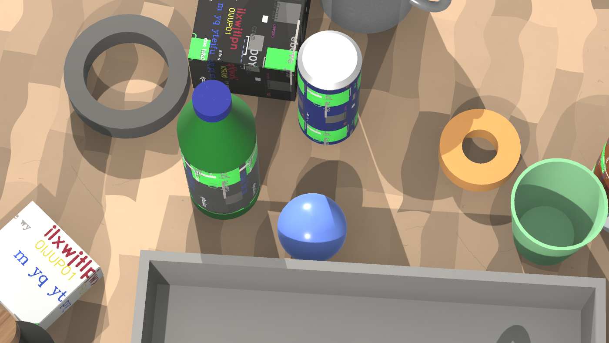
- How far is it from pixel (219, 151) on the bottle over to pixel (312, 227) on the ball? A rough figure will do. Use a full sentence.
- The Euclidean distance from pixel (219, 151) on the bottle to pixel (312, 227) on the ball measures 12 cm.
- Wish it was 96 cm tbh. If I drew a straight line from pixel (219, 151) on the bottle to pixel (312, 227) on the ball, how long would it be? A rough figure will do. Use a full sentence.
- Measured in 3D, the distance from pixel (219, 151) on the bottle to pixel (312, 227) on the ball is 12 cm.
